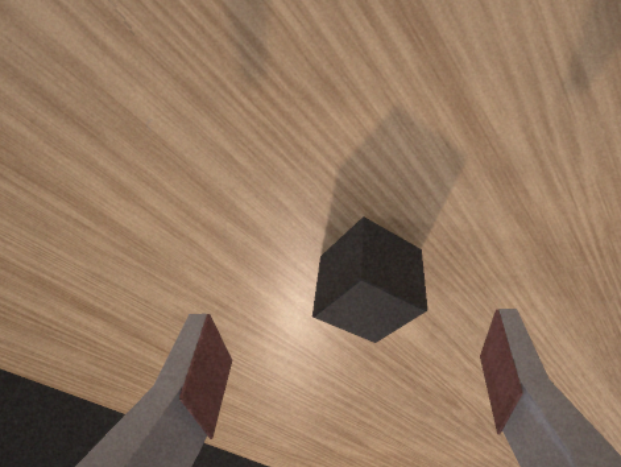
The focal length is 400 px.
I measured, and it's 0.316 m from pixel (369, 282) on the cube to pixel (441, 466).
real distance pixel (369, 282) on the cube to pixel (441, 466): 0.316 m
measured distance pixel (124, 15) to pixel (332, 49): 0.053 m
